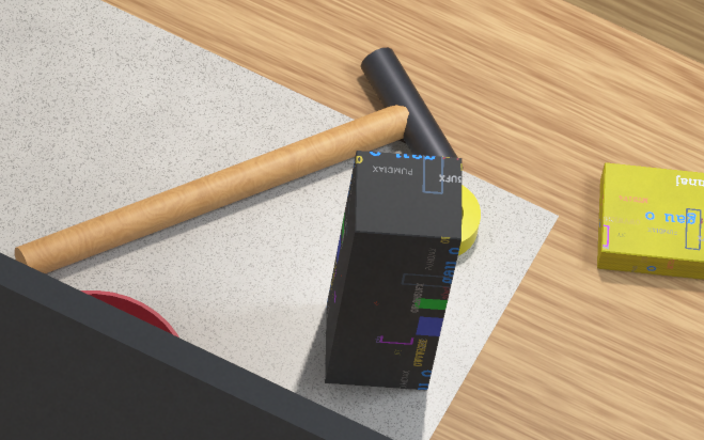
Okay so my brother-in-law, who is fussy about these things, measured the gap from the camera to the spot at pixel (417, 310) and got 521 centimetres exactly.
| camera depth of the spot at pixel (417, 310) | 521 centimetres |
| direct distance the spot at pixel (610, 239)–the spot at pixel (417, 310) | 26 centimetres |
